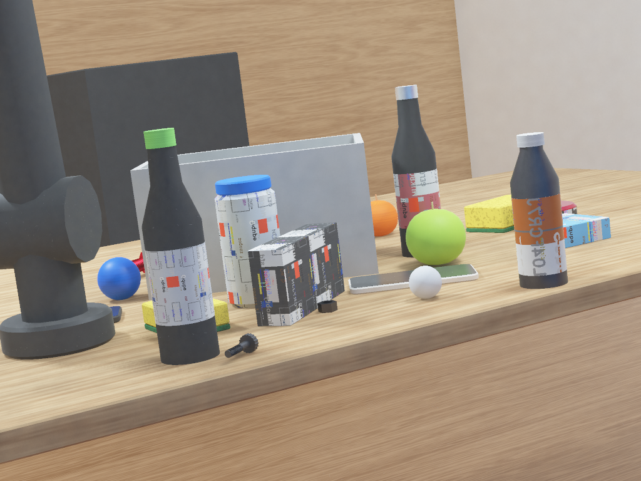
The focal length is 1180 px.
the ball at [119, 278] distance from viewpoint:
1.5 metres
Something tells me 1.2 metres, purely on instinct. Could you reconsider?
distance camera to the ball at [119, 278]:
1.5 metres
